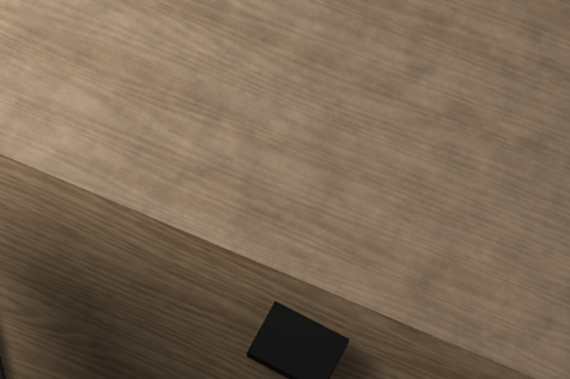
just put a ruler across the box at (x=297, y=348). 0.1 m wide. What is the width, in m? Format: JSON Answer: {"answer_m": 0.1}
